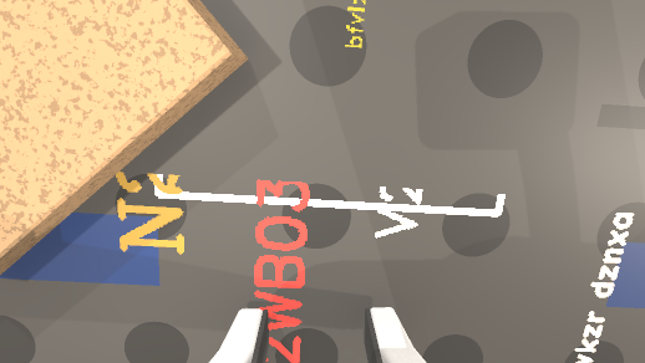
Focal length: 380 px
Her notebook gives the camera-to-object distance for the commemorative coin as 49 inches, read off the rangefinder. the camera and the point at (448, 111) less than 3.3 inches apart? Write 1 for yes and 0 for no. 0
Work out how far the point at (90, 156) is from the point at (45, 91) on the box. 0.7 inches
